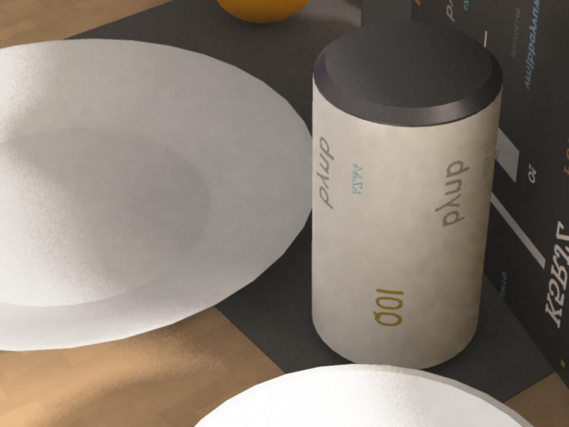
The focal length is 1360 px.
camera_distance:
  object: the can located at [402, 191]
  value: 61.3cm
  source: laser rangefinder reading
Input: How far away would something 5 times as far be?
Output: 306.5cm
